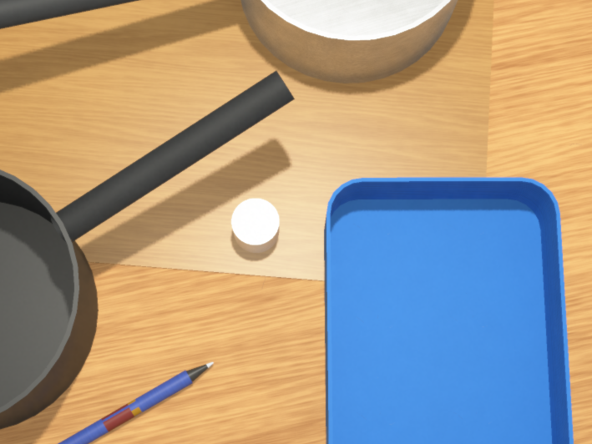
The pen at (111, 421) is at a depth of 824 millimetres.
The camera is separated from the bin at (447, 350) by 842 millimetres.
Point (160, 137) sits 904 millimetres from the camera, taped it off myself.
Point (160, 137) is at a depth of 904 millimetres.
